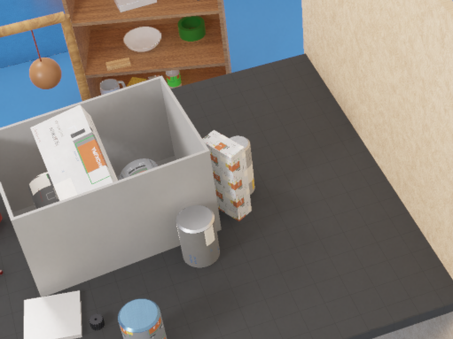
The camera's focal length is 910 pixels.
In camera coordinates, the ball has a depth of 1.89 metres.
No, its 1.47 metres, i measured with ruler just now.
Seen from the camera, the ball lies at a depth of 1.47 metres.
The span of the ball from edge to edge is 0.05 metres.
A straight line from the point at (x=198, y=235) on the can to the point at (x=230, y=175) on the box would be 0.11 metres long.
